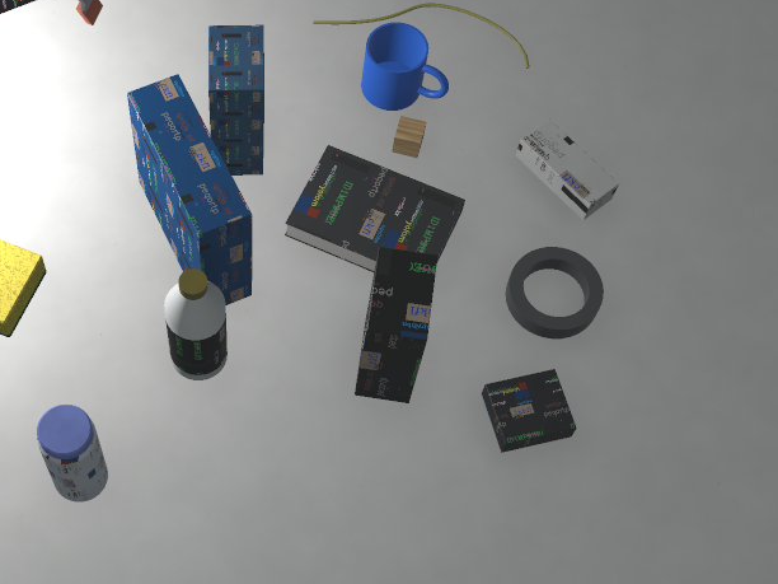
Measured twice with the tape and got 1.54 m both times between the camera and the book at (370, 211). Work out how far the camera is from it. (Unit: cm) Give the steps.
Depth ≈ 154.0 cm (your figure)
No estimate is needed, so the answer is 154.0 cm.
